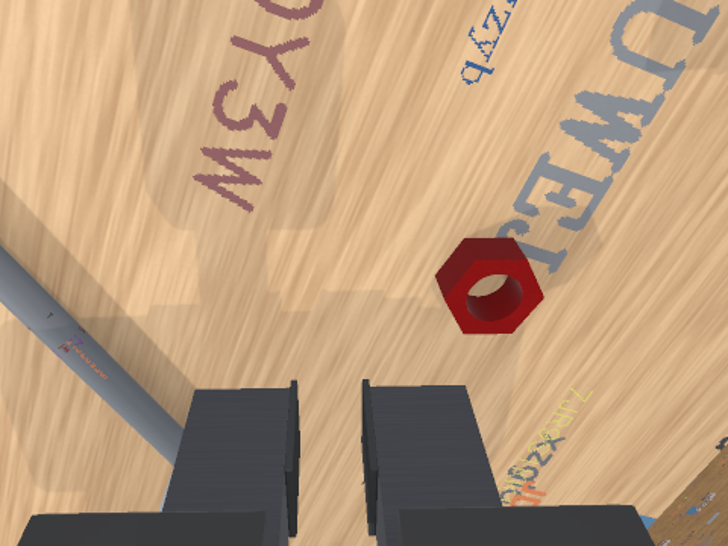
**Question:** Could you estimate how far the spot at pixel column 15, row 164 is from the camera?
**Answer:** Approximately 12.2 centimetres.

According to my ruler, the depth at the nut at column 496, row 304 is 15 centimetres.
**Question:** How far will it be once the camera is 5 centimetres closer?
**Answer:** That would be 10 centimetres.

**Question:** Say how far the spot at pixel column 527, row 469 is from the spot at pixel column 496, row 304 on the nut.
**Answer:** It comes to 6.5 centimetres.

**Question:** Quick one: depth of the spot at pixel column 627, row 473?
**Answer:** It's 19.3 centimetres away.

